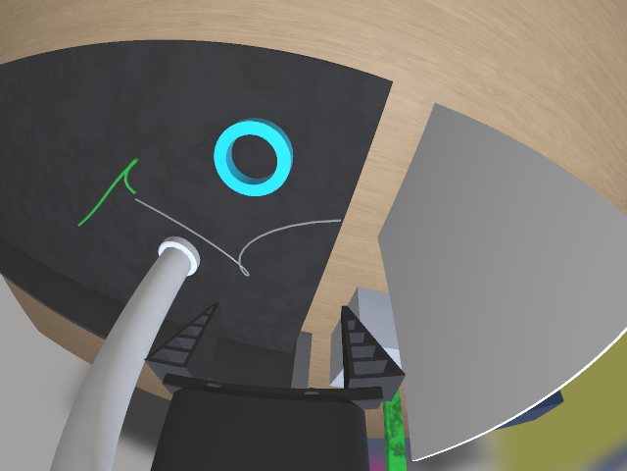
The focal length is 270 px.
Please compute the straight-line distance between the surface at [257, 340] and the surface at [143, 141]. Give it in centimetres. 53.9
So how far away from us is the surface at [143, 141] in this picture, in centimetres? 37.1
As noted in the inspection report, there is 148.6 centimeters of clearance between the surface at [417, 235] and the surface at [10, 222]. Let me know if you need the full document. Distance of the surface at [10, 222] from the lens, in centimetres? 50.9
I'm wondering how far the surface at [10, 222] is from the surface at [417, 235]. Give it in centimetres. 148.6
